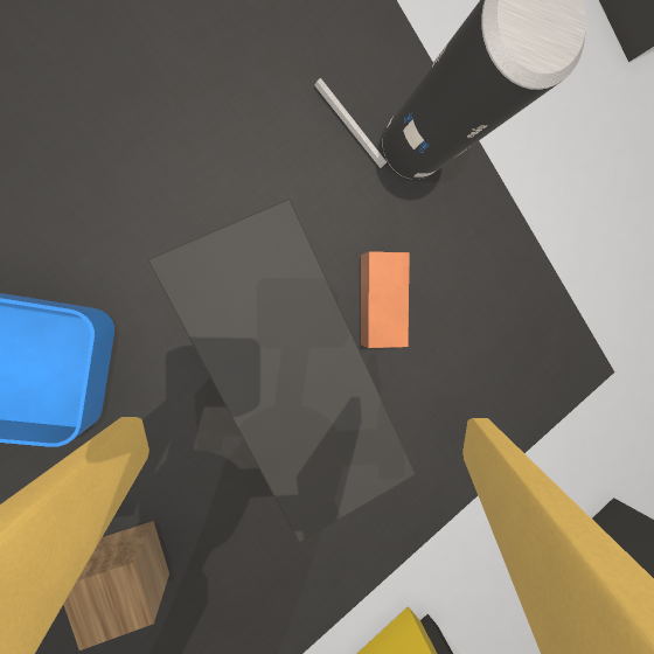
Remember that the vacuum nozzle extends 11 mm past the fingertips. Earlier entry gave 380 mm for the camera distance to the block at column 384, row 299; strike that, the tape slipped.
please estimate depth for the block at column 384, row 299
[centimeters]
27.1 cm
